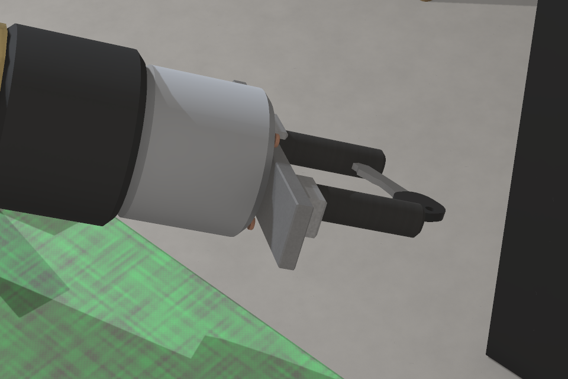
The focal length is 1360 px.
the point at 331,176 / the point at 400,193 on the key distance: 143.8 cm.
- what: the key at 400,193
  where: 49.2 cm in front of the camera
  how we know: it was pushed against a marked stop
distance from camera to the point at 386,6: 216.5 cm.
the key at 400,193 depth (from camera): 49.2 cm.
